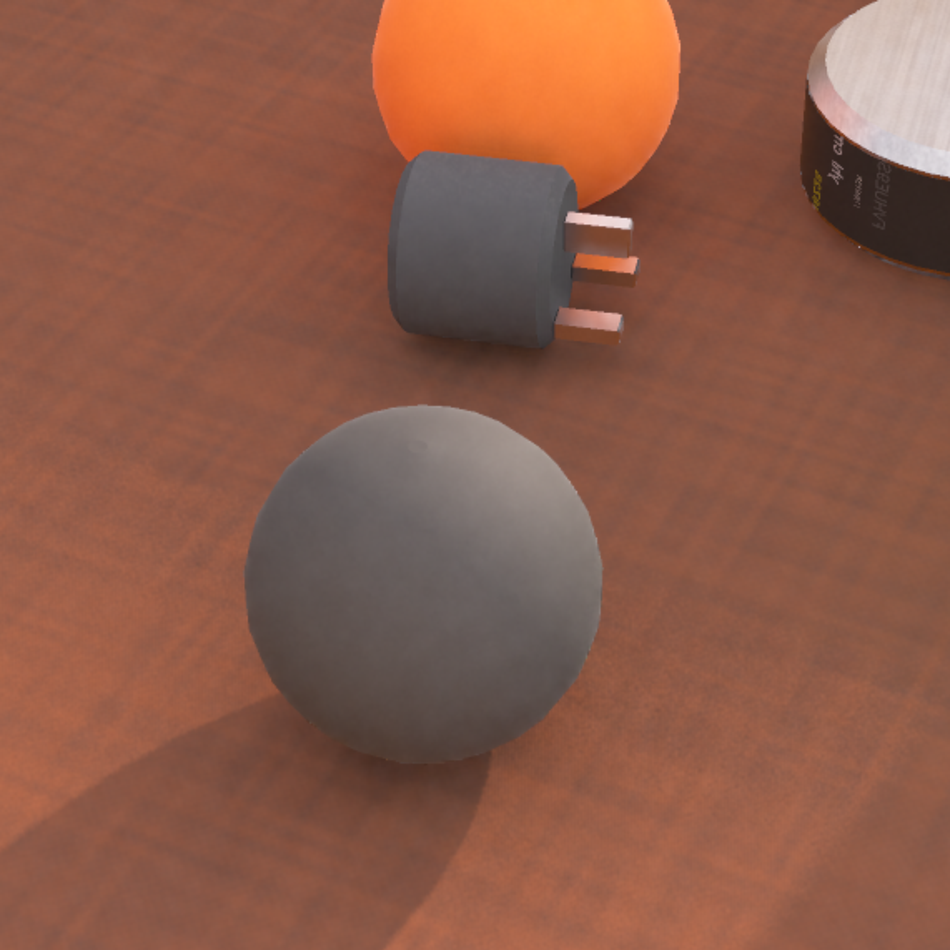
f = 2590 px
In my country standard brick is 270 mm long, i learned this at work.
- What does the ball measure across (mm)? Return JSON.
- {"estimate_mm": 65}
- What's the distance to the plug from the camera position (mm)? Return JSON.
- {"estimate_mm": 562}
